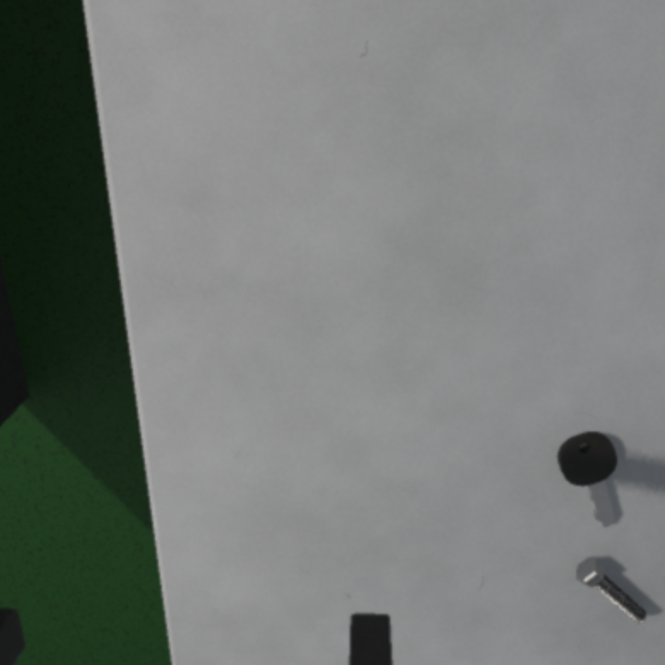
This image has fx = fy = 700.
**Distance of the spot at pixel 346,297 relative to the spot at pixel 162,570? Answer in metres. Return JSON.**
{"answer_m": 0.127}

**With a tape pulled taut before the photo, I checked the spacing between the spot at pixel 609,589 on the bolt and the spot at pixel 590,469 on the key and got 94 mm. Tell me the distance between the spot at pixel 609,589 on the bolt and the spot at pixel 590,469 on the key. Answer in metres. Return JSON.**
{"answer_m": 0.094}

